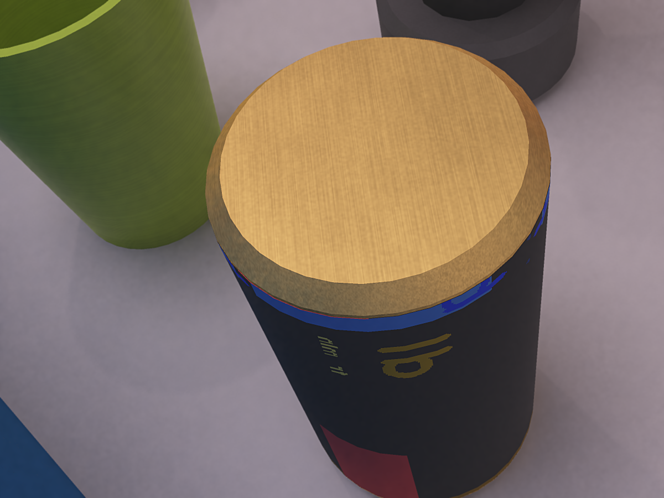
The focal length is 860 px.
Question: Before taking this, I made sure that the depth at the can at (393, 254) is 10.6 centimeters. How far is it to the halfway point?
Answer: 5.3 centimeters.

